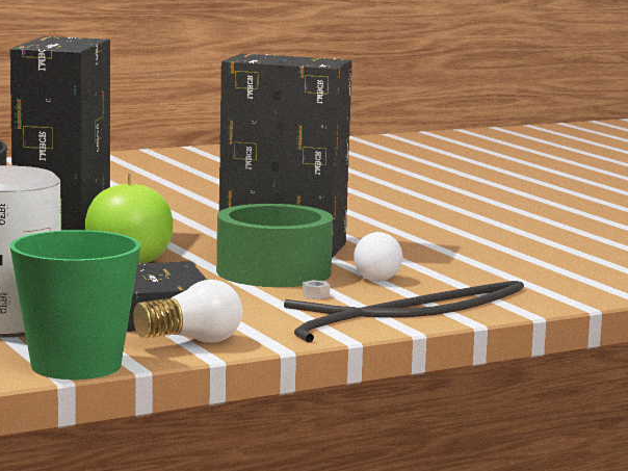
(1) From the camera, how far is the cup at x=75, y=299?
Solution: 105.3 cm
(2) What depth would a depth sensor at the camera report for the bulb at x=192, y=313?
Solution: 113.8 cm
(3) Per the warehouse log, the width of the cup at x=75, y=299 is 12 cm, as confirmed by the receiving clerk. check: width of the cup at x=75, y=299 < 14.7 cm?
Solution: yes
